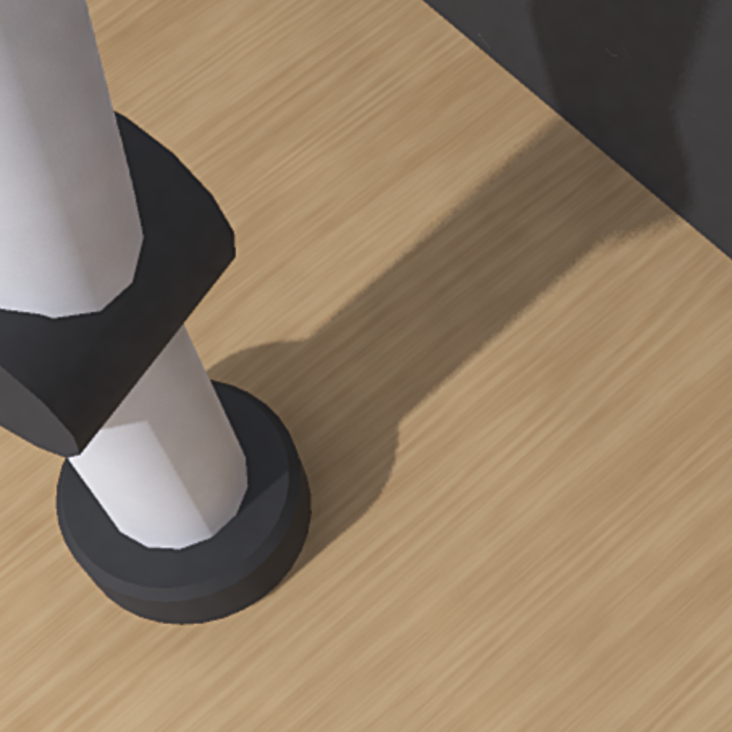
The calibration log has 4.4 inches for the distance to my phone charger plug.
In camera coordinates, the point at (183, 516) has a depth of 21.6 inches.
